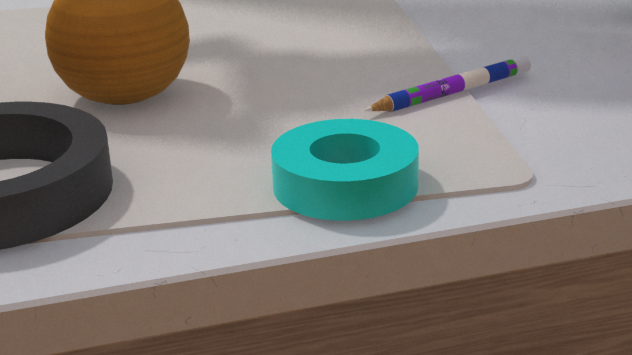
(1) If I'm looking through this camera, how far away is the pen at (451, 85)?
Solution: Roughly 23.1 inches.
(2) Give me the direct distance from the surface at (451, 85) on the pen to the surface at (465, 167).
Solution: Roughly 3.5 inches.
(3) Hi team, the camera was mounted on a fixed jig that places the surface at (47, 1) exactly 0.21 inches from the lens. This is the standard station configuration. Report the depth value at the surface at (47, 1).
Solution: It looks closer to 30.6 inches, so I'd double-check that 0.21 inches.
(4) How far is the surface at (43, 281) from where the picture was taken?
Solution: Roughly 17.2 inches.
